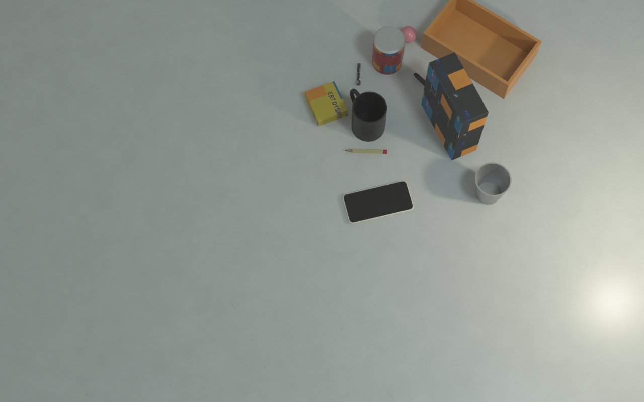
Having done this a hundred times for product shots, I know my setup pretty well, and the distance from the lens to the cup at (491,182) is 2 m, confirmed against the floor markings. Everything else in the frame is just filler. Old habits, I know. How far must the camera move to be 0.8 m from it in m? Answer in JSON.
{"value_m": 1.2}
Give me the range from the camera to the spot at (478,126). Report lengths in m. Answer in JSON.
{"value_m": 1.91}
